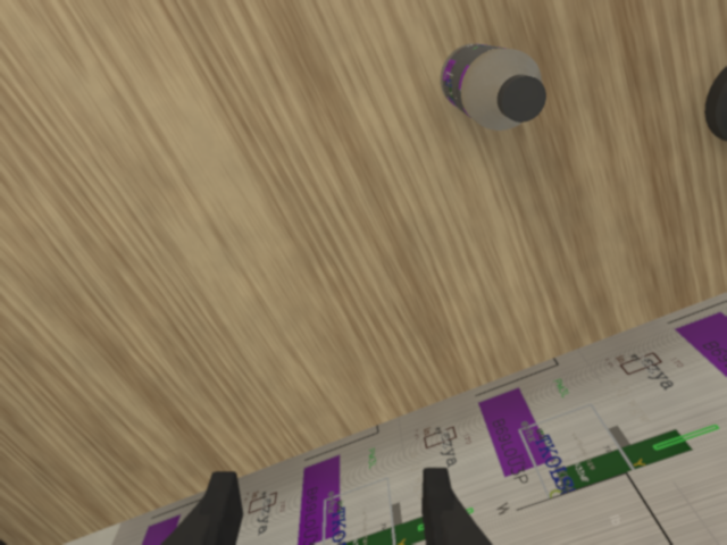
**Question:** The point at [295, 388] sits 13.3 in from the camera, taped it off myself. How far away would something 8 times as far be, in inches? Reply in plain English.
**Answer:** It works out to 106.4 in.

